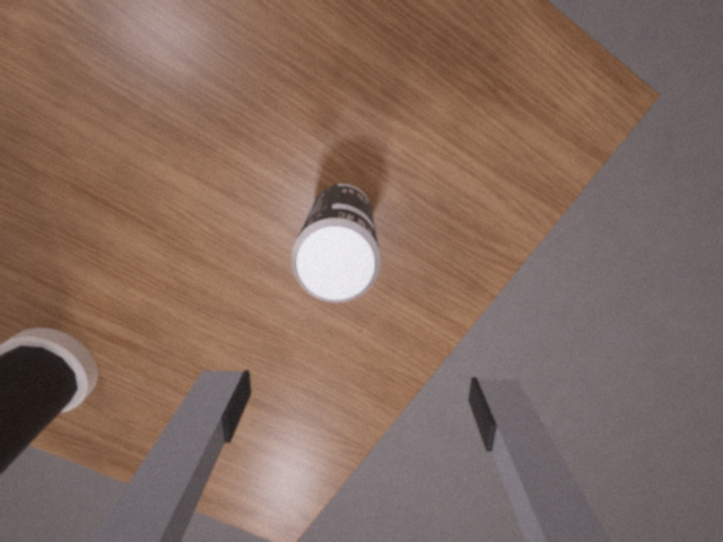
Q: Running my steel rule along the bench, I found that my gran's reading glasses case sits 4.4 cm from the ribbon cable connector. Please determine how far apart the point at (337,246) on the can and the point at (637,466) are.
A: Roughly 200.7 cm.
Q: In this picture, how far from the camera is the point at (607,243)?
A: Roughly 130.5 cm.
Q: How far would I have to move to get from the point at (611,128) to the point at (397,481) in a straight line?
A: Roughly 165.5 cm.
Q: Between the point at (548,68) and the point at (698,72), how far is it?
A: Roughly 120.2 cm.
